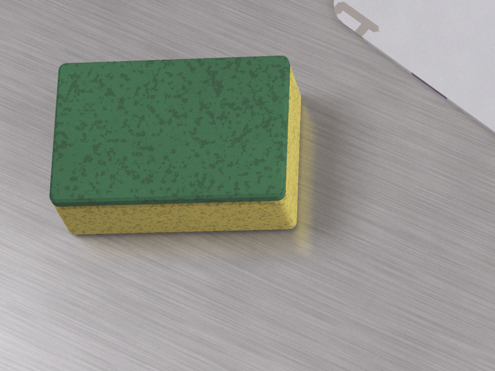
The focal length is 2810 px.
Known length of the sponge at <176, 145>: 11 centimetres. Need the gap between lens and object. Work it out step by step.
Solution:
True span ≈ 11.0 cm, as given
Endpoints: (52, 148), (299, 142)
Span in pixels = √((299 - 52)² + (148 - 142)²) = 247 px
Depth = focal length × true span / span in pixels = 2810 × 11.0 / 247 = 125.1 cm
